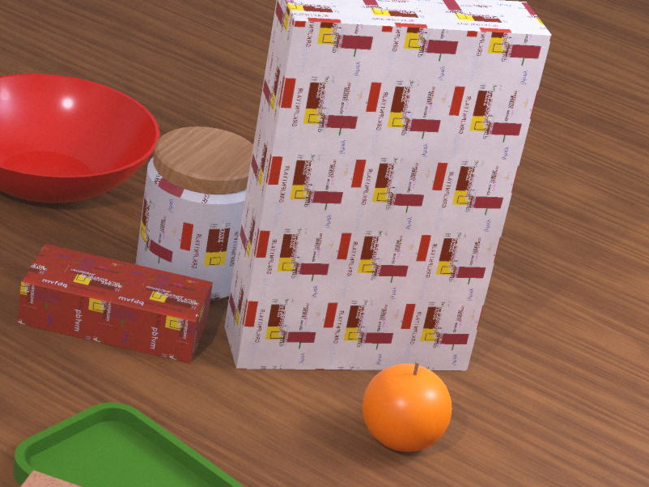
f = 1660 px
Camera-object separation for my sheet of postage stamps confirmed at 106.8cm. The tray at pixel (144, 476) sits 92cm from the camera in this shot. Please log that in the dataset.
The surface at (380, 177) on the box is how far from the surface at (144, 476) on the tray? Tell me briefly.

22cm

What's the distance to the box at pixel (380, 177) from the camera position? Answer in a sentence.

That's 97.3cm.

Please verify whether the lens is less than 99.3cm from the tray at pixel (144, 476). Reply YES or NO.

YES.

